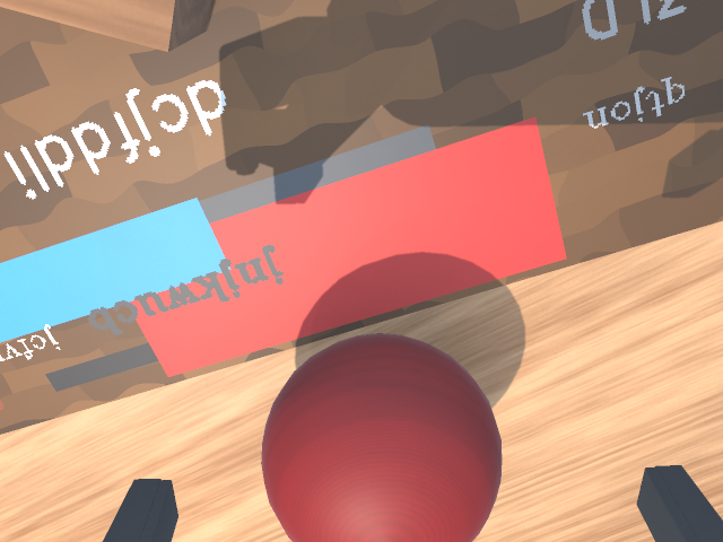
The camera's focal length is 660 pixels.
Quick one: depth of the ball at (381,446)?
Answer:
16.8 cm.
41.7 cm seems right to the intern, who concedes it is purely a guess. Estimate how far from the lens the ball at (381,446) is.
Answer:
16.8 cm.
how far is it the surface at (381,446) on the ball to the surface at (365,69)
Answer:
10.4 cm.
